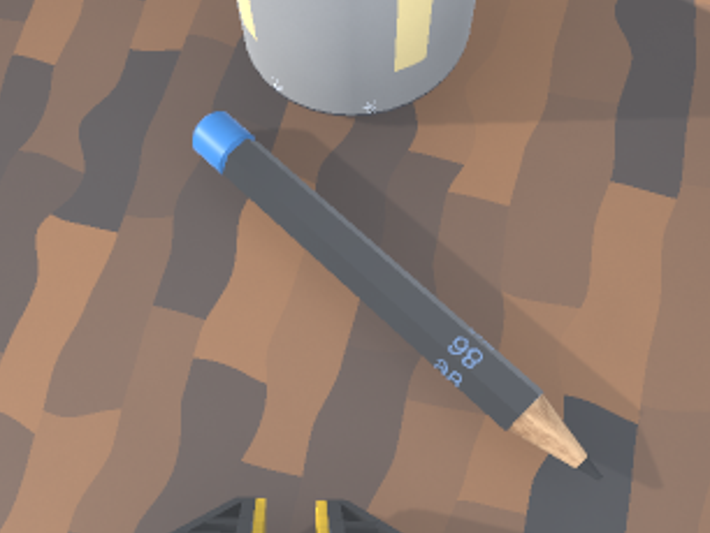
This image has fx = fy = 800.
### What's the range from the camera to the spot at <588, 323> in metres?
0.167

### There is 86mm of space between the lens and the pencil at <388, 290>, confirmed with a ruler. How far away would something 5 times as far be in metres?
0.43

